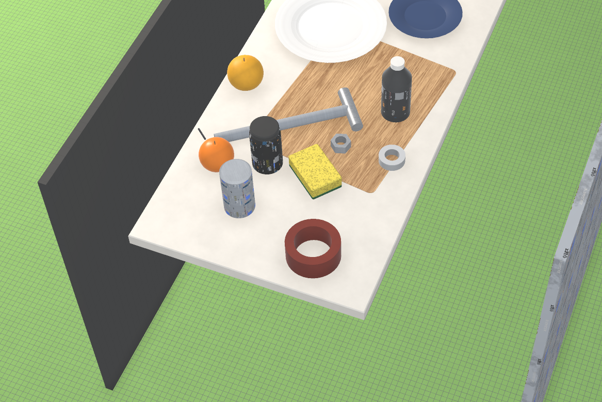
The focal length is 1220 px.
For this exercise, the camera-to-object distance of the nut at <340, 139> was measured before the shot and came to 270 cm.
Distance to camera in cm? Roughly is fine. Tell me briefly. That's 270 cm.
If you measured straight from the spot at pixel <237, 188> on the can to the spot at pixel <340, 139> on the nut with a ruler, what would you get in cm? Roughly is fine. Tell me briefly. 31 cm
